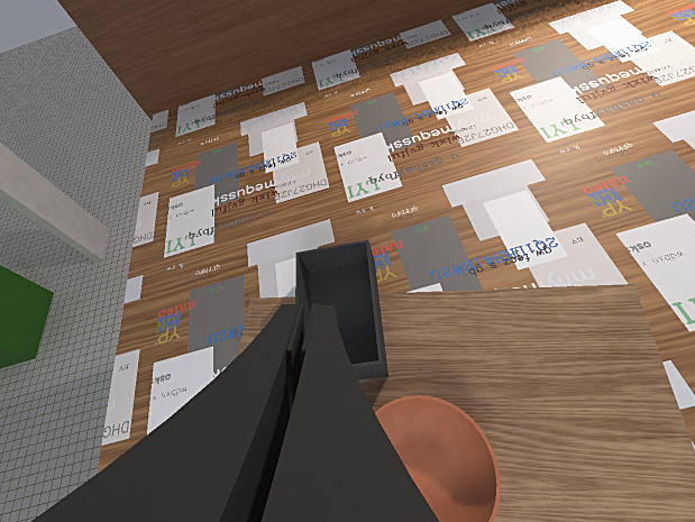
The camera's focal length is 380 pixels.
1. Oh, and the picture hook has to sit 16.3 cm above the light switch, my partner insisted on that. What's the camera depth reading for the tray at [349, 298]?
about 45.9 cm
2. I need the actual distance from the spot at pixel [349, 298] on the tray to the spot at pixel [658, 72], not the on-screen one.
about 55.5 cm
